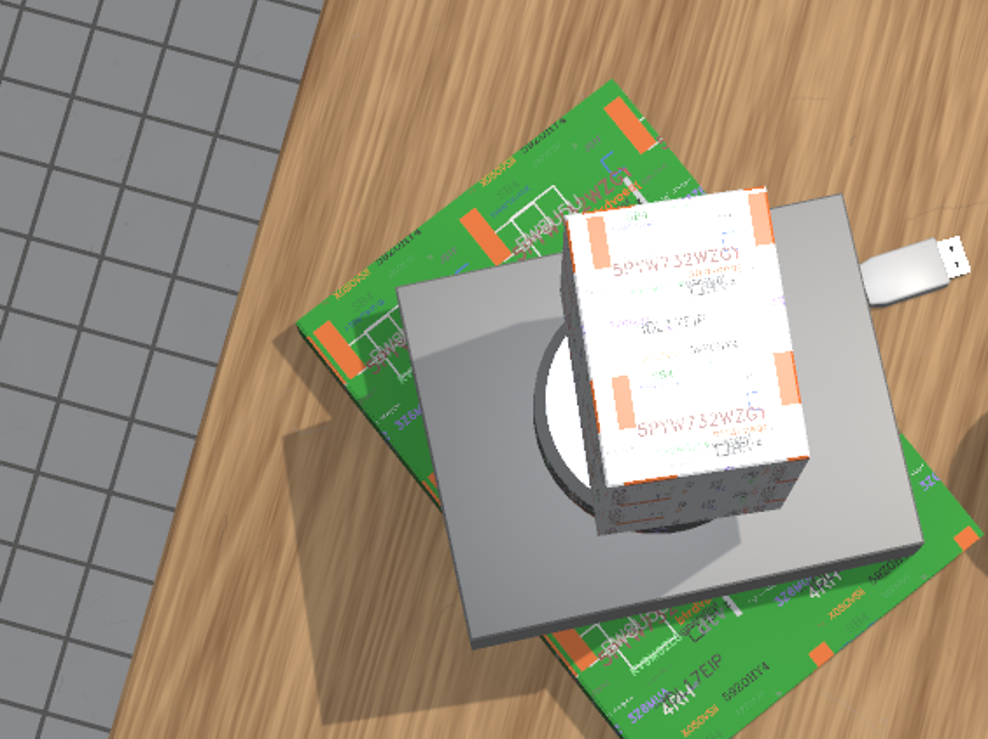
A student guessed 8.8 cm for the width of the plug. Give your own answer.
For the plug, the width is 1.8 cm.
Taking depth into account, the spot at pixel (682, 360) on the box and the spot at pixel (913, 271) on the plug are 25 cm apart.
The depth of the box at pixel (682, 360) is 112.3 cm.
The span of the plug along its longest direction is 3.9 cm.
